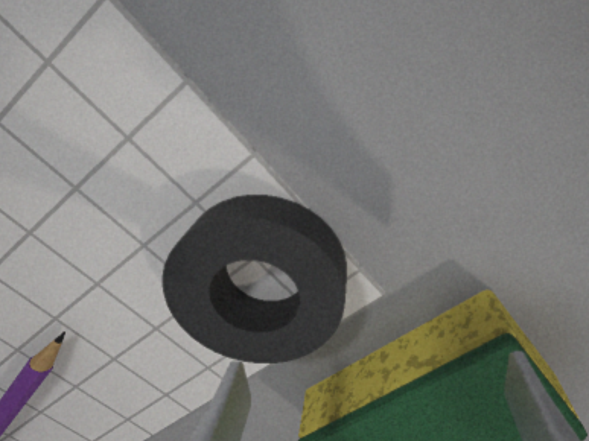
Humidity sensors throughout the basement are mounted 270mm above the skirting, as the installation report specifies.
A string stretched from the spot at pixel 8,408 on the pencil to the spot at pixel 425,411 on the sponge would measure 191mm.
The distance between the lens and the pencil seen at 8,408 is 207mm.
